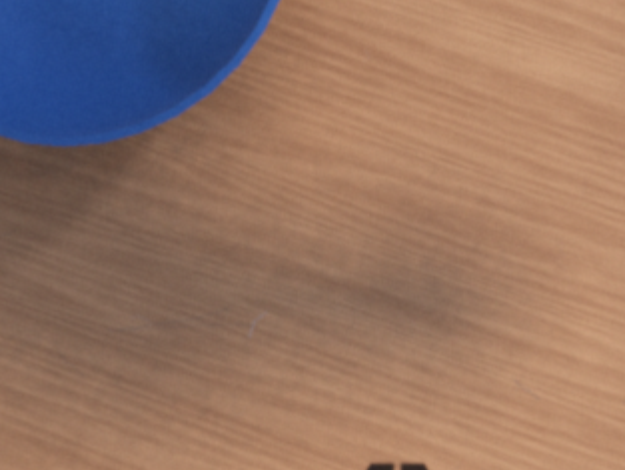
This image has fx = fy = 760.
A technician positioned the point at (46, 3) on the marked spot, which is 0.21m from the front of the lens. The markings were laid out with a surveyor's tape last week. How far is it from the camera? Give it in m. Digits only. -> 0.21
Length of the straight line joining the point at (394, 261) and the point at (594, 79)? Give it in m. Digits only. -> 0.07
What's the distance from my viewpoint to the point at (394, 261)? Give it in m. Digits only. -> 0.19
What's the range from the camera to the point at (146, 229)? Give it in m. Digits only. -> 0.2
